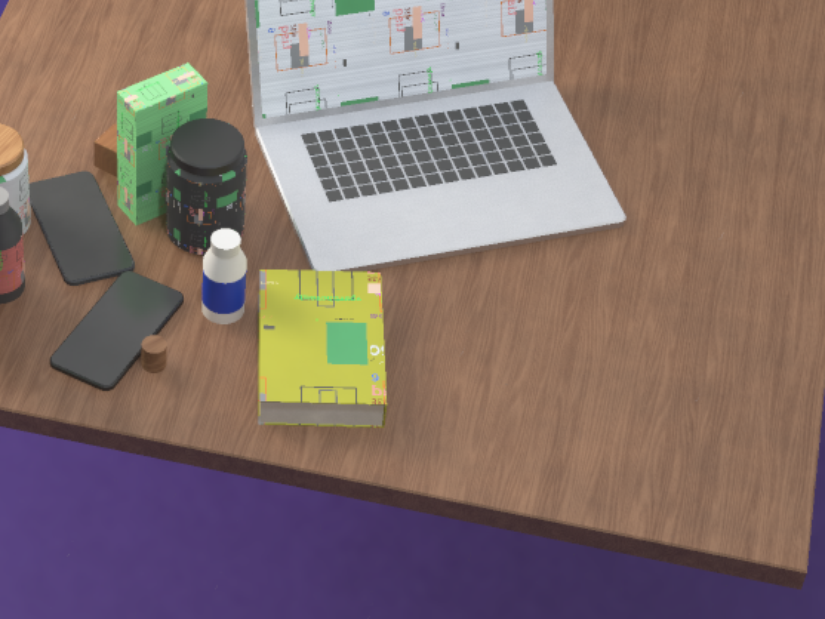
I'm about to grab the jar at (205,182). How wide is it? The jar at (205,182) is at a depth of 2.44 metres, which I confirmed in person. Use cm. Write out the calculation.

Depth = 244.0 cm (as stated)
Endpoints: (168, 185), (245, 188)
Apparent span = sqrt((245 - 168)^2 + (188 - 185)^2) = 77 px
Focal length: about 2350 px
Real span = depth * apparent span / focal length = 244.0 * 77 / 2350 = 8.0 cm
